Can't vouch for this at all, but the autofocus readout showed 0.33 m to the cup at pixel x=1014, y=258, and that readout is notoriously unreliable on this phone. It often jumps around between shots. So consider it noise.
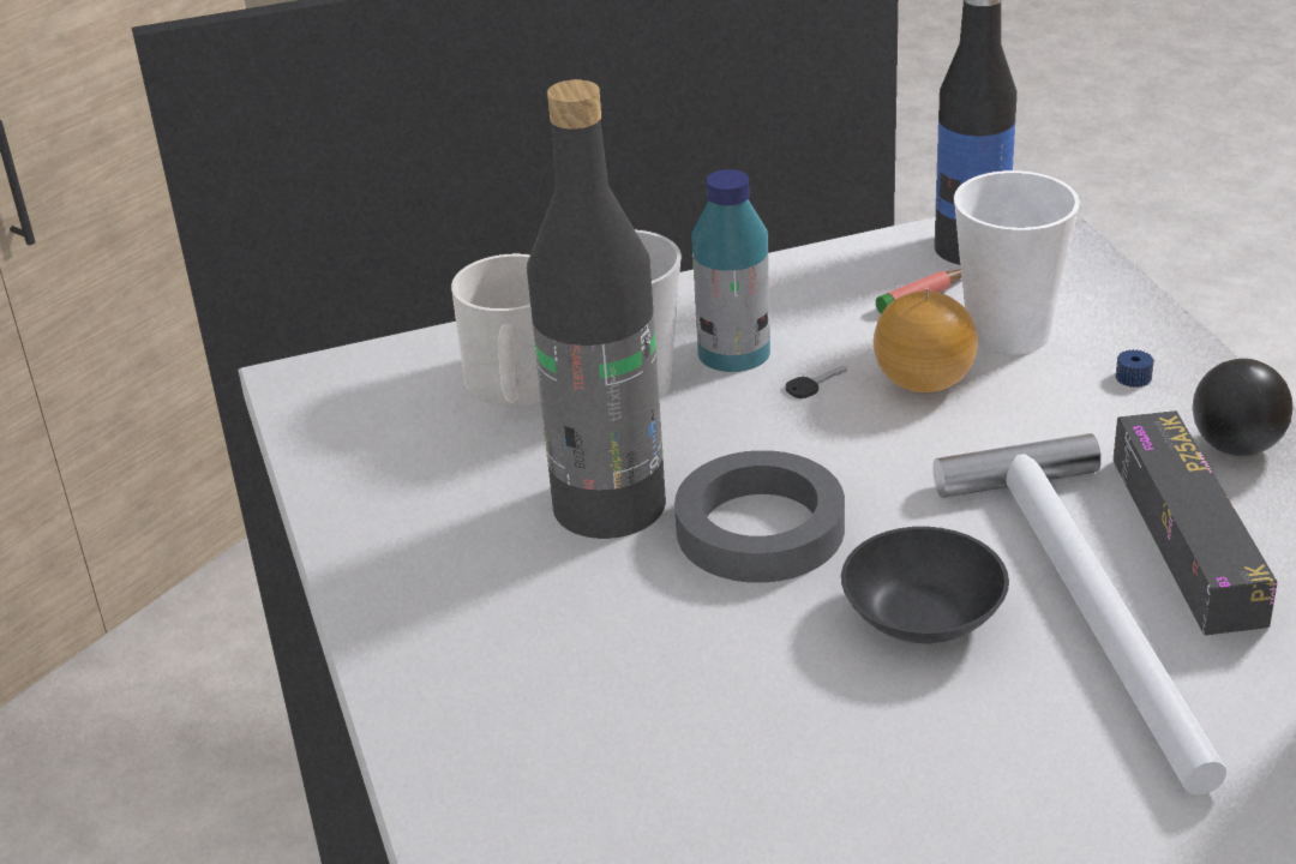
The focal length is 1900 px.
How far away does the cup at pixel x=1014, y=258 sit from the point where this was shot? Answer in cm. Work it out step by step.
Actual span ≈ 7.6 cm
Endpoints: (960, 262), (1066, 262)
Span in the image = 1066 − 960 = 106 px
Distance = focal length × actual span ÷ span in the image = 1900 × 7.6 ÷ 106 = 136.2 cm
